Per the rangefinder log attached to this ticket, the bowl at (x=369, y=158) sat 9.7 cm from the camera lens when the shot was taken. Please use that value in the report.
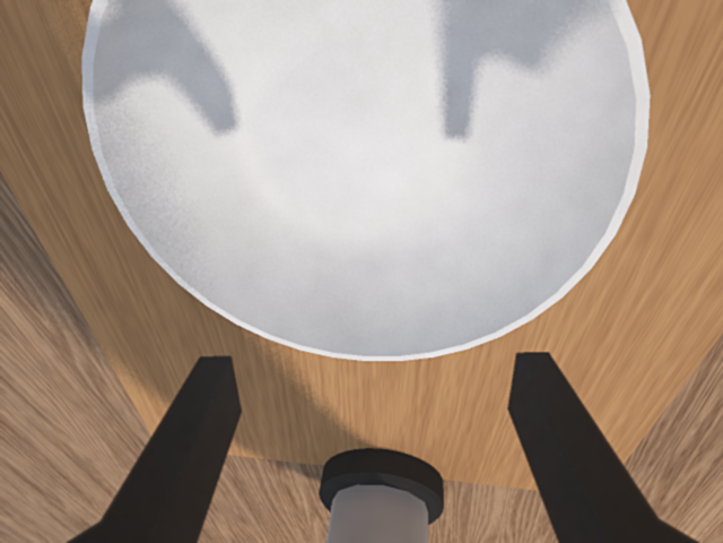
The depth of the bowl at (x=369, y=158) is 9.7 cm.
